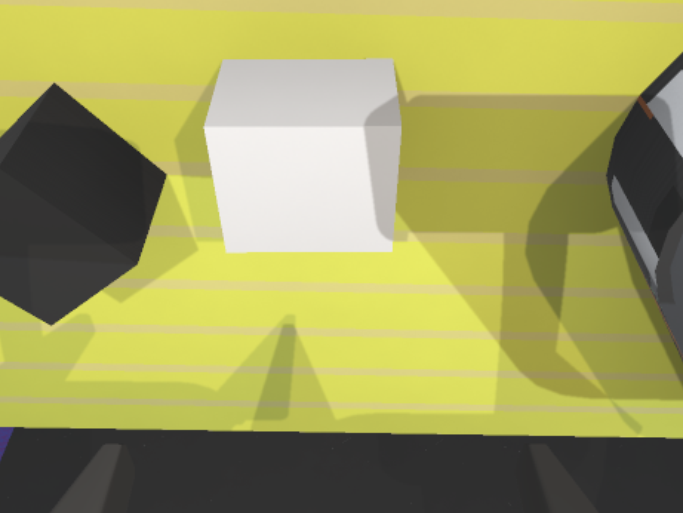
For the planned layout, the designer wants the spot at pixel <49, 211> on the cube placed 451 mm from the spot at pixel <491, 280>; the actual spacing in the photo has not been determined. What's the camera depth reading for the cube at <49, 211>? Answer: approximately 161 mm
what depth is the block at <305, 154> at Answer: approximately 158 mm
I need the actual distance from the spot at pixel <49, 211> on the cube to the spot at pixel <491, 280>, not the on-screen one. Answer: approximately 156 mm
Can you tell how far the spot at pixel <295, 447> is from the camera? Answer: approximately 692 mm
